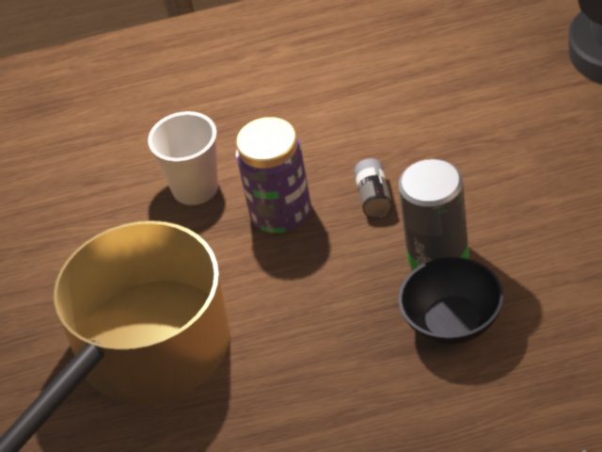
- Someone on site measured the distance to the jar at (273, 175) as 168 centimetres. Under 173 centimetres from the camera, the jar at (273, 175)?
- yes
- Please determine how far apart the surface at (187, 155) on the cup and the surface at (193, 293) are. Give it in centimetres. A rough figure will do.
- 18 centimetres
